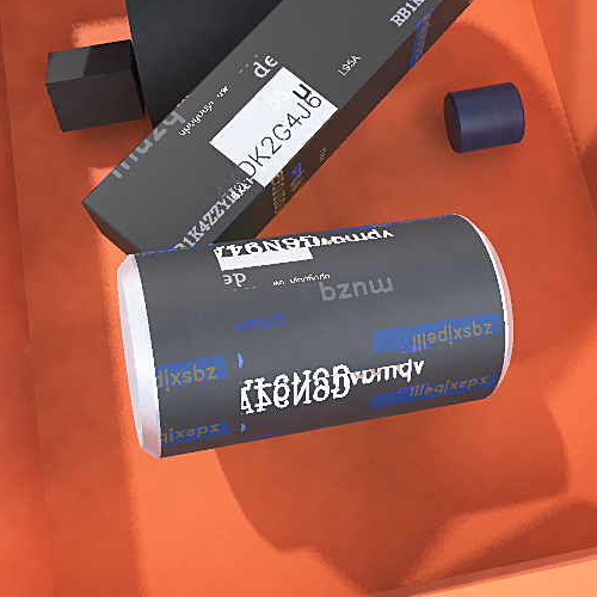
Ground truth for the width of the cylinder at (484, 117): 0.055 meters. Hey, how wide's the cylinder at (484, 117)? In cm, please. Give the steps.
Actual size ≈ 5.5 cm (as stated)
No estimate is needed, so the answer is 5.5 cm.
